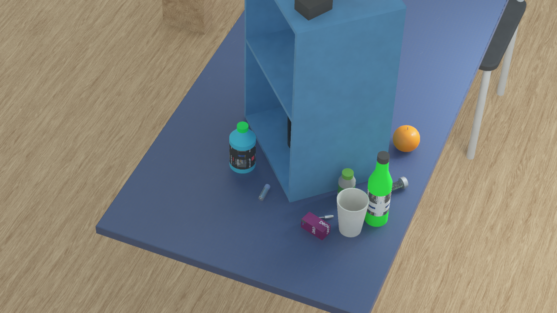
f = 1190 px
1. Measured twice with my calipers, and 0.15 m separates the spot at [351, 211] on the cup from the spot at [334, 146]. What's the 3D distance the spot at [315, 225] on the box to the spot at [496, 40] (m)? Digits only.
1.19
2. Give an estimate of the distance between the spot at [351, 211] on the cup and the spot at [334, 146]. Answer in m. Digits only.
0.15
